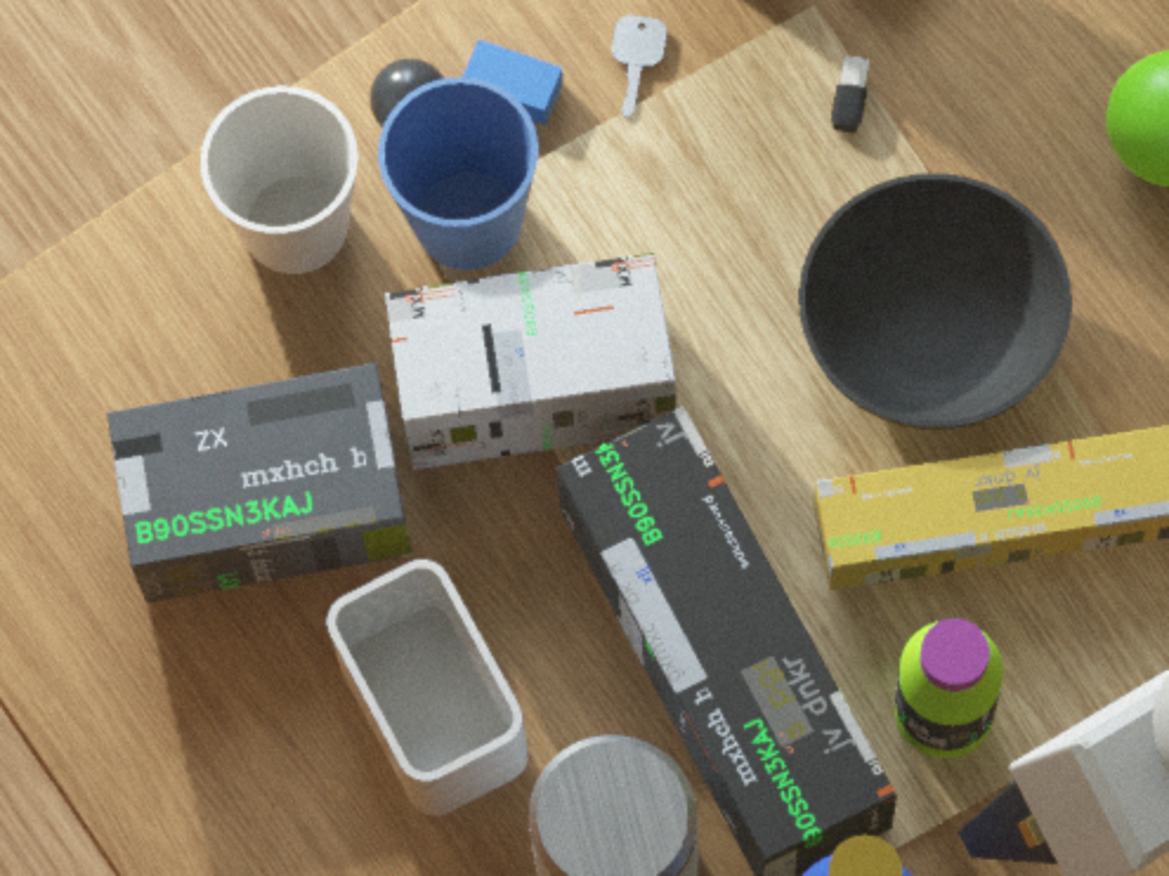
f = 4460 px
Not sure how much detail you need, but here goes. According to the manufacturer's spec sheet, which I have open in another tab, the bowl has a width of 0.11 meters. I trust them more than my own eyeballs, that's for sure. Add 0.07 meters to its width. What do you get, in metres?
0.18
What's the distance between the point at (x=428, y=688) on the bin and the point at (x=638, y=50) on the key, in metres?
0.3
